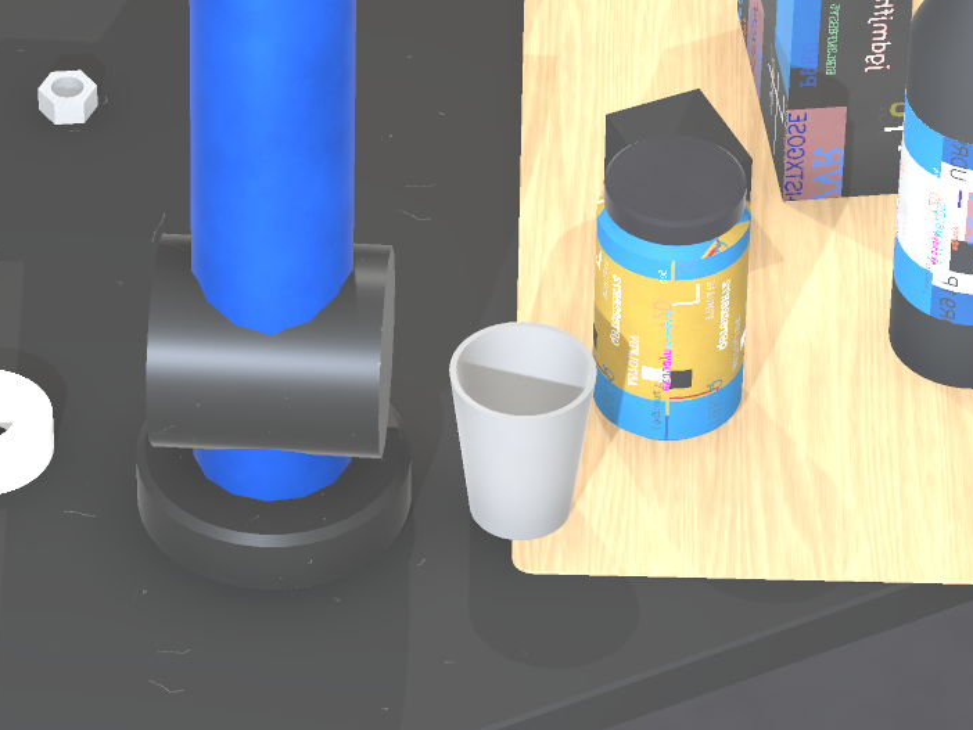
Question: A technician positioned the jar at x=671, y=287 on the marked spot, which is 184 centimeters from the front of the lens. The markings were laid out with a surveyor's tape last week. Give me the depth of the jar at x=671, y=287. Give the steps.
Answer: Distance = 184.0 cm (your figure)
So the depth is 184.0 cm.
